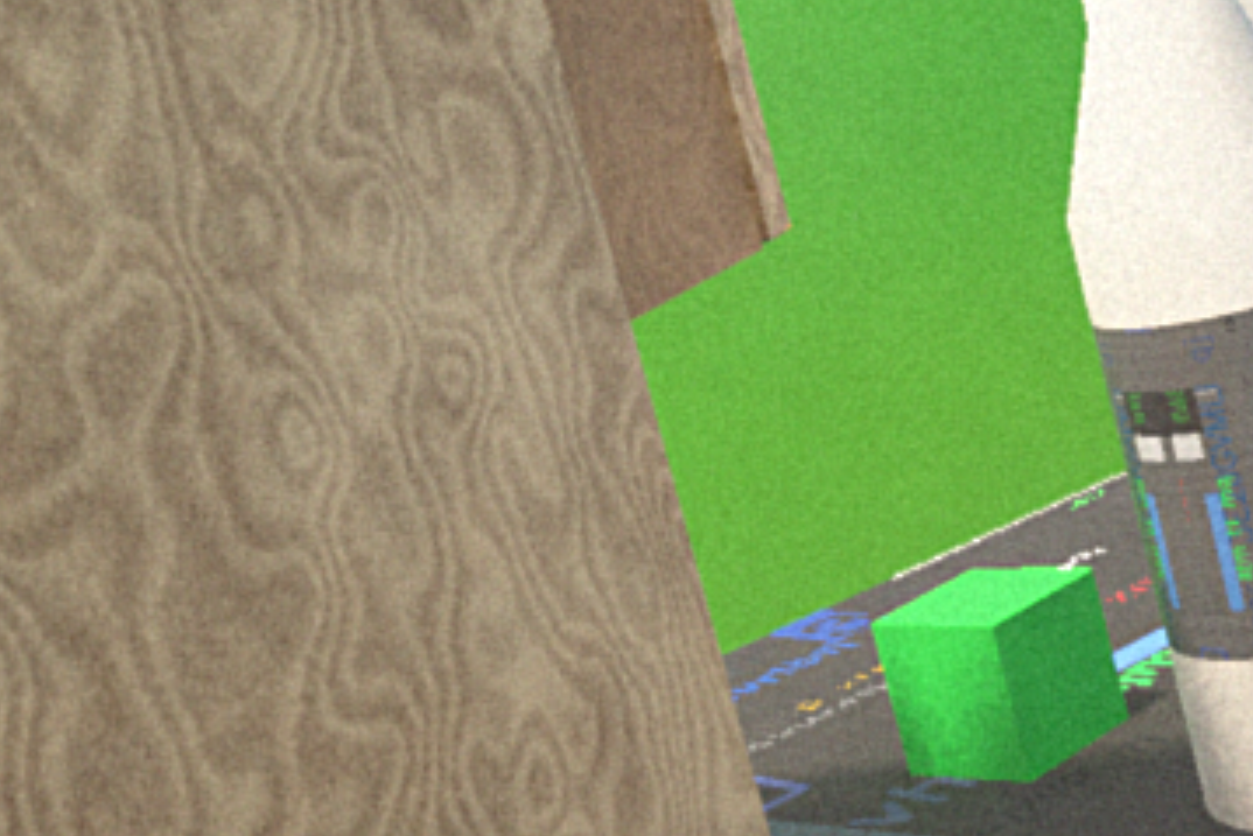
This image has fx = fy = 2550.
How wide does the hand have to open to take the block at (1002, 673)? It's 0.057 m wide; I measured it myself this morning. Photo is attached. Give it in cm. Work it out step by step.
Actual span = 5.7 cm (your figure)
Answer: 5.7 cm
